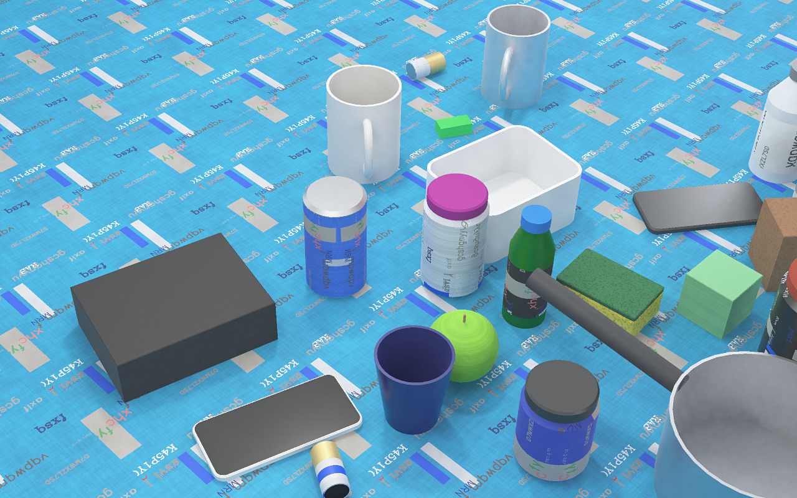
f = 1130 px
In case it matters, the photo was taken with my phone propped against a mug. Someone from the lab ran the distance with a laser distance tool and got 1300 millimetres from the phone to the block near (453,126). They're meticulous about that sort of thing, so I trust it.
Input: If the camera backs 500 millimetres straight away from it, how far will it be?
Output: 1800 millimetres
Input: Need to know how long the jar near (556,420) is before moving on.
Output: 101 millimetres
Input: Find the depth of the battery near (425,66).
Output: 1385 millimetres
